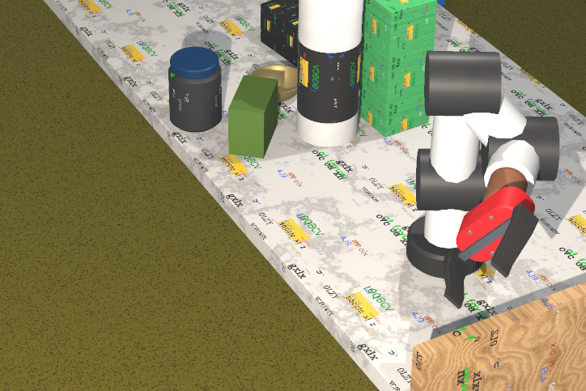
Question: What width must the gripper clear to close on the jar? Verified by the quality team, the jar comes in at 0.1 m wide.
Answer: 0.1 m.

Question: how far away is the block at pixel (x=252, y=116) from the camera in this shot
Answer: About 2.94 m.

